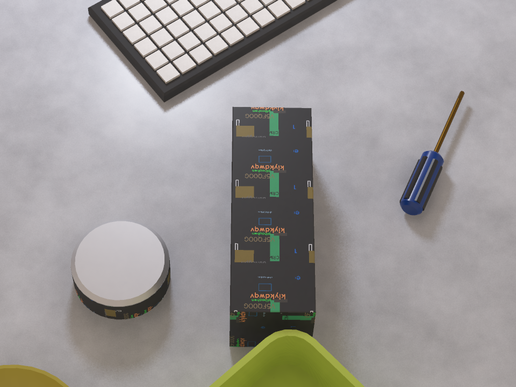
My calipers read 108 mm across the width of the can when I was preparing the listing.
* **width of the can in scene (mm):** 108
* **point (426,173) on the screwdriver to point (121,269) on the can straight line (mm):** 375
